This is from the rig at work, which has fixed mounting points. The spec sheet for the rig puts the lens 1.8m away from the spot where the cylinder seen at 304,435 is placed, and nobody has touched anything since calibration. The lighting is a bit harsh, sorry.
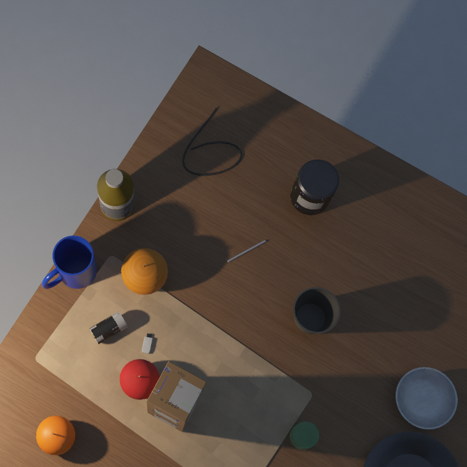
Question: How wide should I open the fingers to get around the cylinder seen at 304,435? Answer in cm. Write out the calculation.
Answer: Depth ≈ 180.0 cm (given)
Edges: (290, 435), (318, 435)
Size in pixels = 318 - 290 = 28 px
Focal length ≈ 1020 px
Physical size = depth × size in pixels / focal length = 180.0 × 28 / 1020 = 4.9 cm
